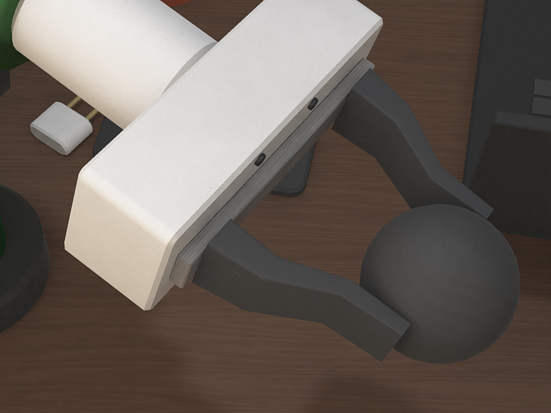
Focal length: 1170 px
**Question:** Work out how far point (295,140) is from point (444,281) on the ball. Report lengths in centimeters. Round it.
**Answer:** About 8 cm.

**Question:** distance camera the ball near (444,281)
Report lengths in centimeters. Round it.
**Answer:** Around 39 cm.

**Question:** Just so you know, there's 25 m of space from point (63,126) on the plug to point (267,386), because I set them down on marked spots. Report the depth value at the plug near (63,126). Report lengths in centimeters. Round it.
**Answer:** That's 87 cm.

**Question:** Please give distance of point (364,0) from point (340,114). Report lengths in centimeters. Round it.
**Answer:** Roughly 53 cm in a straight line.

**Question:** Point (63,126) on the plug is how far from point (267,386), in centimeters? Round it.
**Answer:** I think there's been a mix-up: it looks like 25 cm, not 25 m.

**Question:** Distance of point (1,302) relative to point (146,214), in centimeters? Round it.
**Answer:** 42 cm

